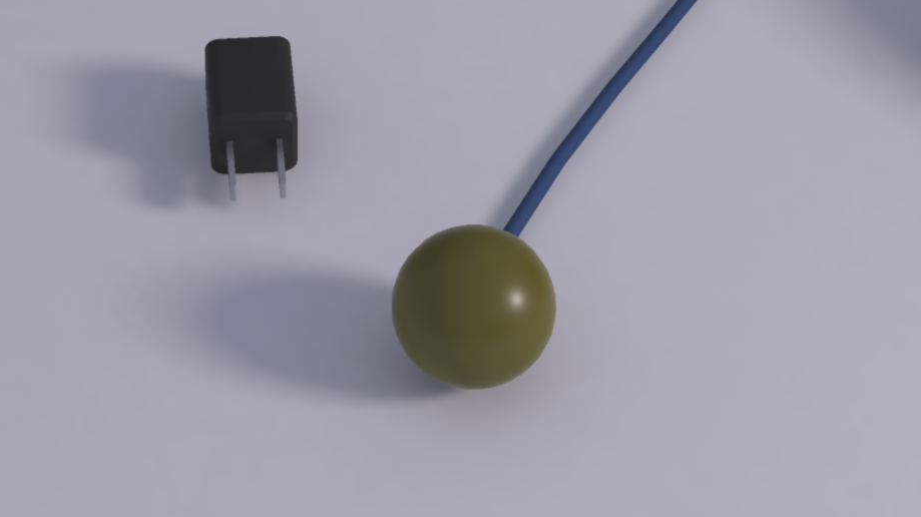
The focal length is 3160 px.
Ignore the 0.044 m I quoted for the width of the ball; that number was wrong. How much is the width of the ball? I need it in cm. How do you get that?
Distance from the camera ≈ 75.5 cm
Edges: (392, 307), (555, 307)
Apparent size = 555 - 392 = 163 px
Actual size = distance from the camera * apparent size / focal length = 75.5 * 163 / 3160 = 3.9 cm
